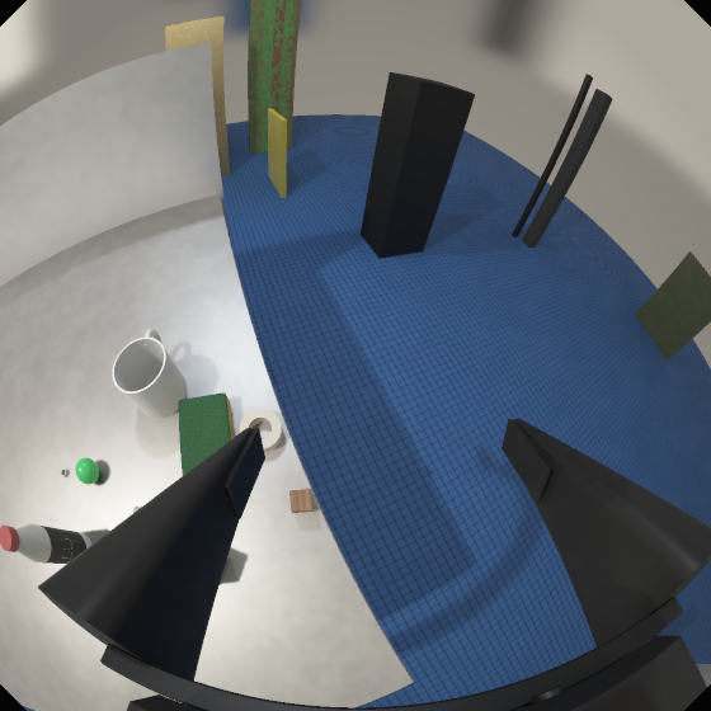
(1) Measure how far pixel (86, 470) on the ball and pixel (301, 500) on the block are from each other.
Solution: approximately 0.315m
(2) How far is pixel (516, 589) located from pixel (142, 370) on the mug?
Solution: approximately 1.284m
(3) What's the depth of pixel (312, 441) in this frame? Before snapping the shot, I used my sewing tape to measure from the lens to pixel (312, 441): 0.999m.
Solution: 0.999m
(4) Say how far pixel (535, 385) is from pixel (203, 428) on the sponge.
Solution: approximately 1.379m
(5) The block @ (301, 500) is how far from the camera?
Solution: approximately 0.323m
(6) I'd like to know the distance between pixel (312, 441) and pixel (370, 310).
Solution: approximately 0.647m
